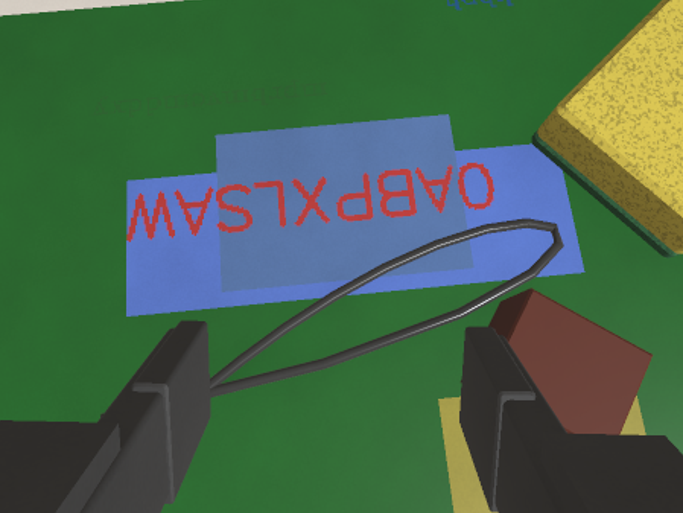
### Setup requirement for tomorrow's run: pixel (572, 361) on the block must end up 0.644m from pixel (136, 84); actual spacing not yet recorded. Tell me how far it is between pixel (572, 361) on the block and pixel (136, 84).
0.179m.

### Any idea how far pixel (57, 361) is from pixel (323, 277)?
0.093m.

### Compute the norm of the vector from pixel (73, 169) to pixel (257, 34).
0.087m.

